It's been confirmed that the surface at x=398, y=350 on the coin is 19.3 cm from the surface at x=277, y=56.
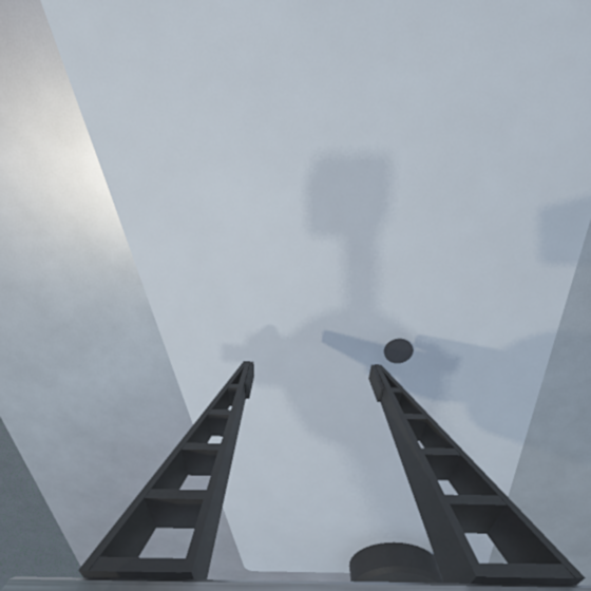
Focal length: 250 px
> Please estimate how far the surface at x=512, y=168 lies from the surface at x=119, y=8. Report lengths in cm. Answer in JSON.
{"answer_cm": 22.2}
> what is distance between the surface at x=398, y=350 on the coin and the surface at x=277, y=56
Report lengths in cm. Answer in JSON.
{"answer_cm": 19.3}
